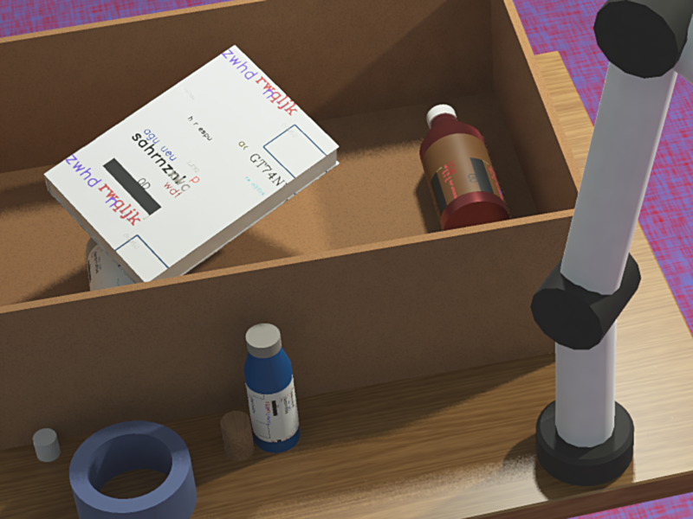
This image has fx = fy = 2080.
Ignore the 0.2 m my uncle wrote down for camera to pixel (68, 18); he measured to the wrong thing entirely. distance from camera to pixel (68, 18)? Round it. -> 3.6 m.
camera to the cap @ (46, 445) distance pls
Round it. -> 1.9 m.
